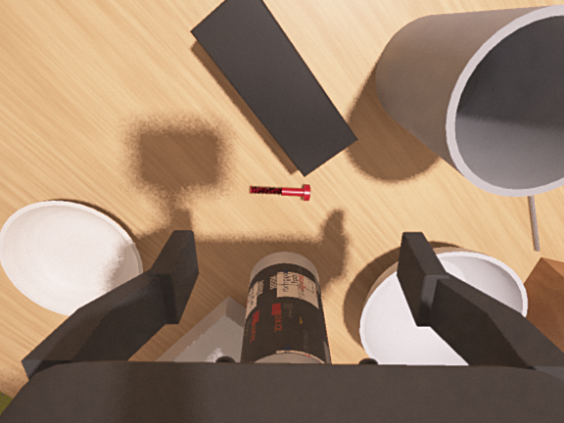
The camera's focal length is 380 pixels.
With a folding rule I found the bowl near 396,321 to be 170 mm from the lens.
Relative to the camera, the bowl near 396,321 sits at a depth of 170 mm.
